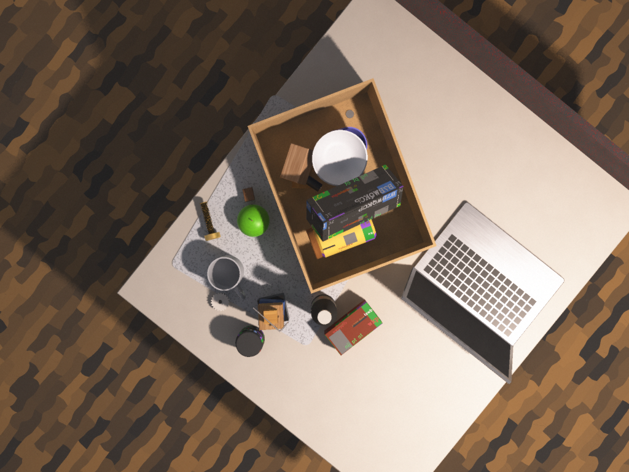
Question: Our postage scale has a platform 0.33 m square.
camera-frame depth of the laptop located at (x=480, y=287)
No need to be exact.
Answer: 2.1 m.

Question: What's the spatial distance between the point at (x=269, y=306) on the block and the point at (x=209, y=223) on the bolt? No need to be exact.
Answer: 0.3 m.

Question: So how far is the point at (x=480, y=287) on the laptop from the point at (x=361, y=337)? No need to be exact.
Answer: 0.3 m.

